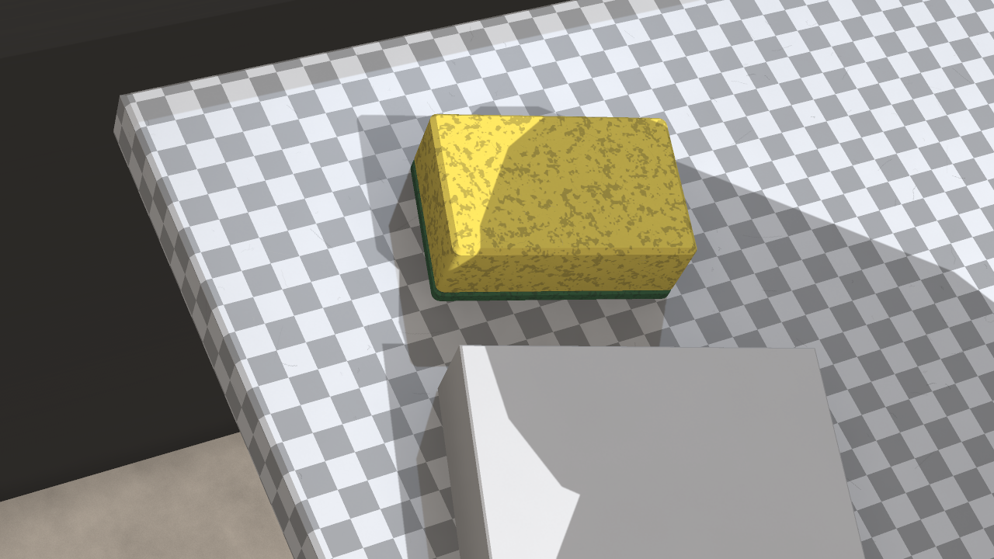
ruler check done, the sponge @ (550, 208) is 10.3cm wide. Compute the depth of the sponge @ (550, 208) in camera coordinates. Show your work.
Physical size = 10.3 cm (your figure)
Edge pixels: (553, 116), (555, 299)
Apparent size = sqrt((555 - 553)^2 + (299 - 116)^2) = 183 px
Focal length: about 2010 px
Distance = focal length * physical size / apparent size = 2010 * 10.3 / 183 = 113.1 cm
